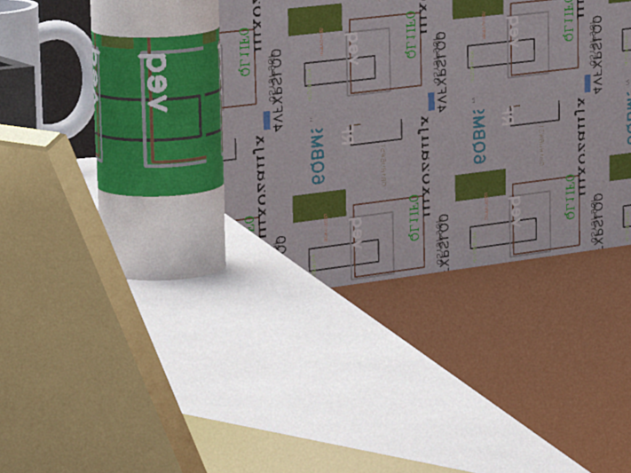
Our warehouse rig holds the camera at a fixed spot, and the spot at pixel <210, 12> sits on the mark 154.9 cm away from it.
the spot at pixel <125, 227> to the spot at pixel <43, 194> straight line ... 68.7 cm
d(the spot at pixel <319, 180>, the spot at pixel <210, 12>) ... 385.7 cm
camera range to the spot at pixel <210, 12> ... 154.9 cm
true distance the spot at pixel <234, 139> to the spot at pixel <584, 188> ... 68 cm
